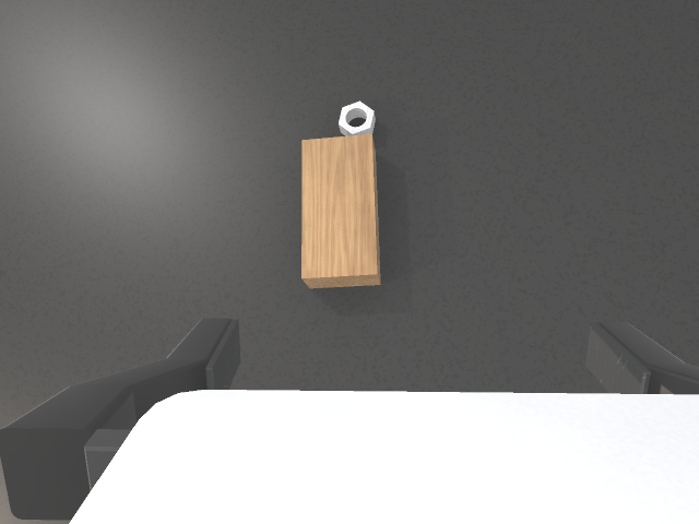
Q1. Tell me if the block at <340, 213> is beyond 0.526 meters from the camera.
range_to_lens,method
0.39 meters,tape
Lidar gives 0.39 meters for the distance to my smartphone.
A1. No.

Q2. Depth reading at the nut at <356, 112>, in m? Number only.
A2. 0.436

